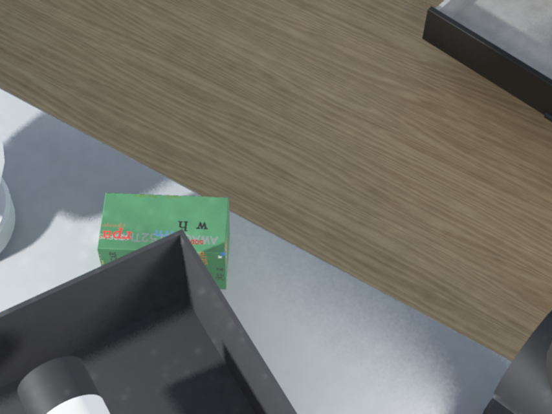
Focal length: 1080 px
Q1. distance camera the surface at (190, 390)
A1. 1009 millimeters

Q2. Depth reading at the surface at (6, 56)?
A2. 2117 millimeters

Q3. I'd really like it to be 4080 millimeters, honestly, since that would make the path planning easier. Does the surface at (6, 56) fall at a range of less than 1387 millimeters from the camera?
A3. no

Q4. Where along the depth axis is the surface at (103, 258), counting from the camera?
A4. 1032 millimeters

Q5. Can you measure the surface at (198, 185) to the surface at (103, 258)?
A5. 924 millimeters

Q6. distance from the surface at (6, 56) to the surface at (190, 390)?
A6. 1285 millimeters

